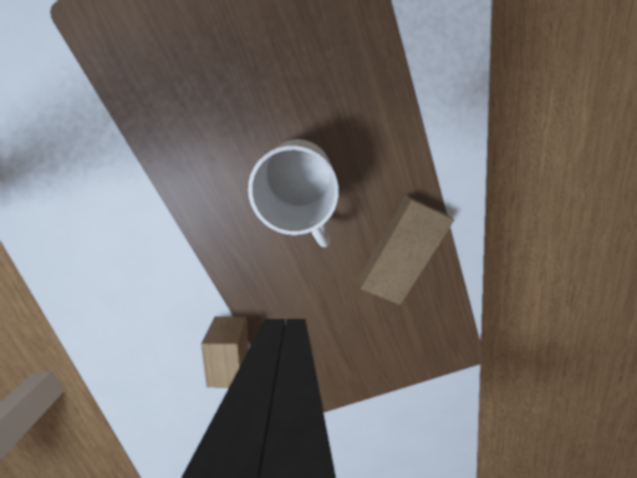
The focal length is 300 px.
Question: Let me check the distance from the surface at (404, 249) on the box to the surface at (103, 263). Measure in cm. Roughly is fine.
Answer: 41 cm

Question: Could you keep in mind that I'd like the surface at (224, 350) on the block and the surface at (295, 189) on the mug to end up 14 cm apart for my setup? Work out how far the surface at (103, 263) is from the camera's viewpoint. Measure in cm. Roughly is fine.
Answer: 42 cm

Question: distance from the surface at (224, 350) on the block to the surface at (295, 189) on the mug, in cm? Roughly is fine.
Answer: 23 cm

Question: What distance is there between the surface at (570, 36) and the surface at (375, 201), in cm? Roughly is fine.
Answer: 124 cm

